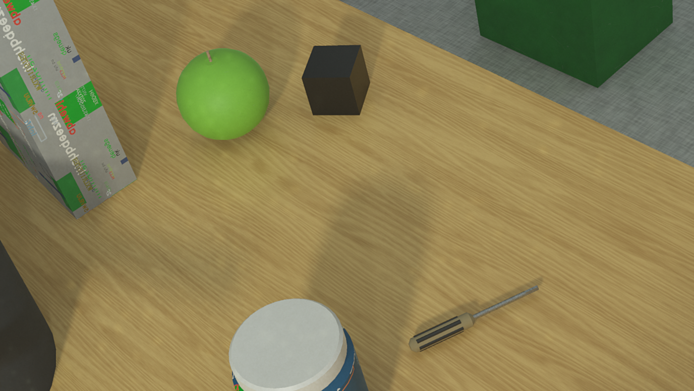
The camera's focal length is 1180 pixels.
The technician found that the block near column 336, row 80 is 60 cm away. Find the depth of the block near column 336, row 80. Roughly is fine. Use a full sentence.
The z-distance from the camera to the block near column 336, row 80 is 60 cm.

